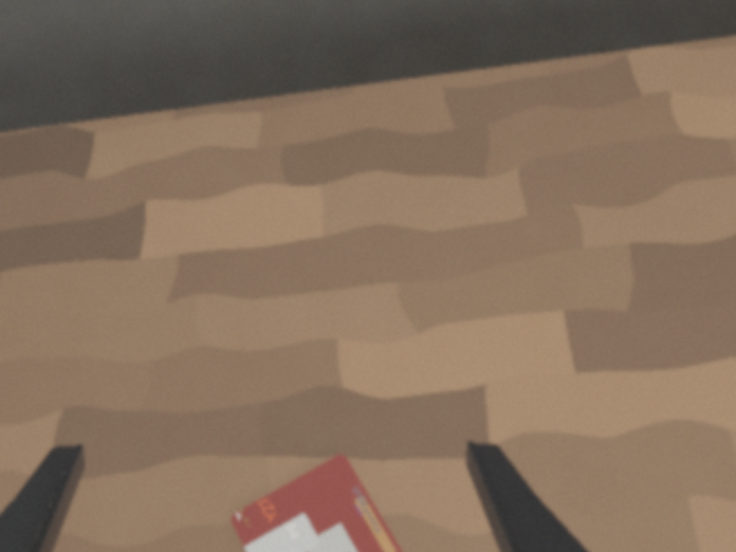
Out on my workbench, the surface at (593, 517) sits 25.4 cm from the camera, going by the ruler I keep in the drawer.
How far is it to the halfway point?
That would be 12.7 cm.
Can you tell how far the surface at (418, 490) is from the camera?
The depth is 26.2 cm.
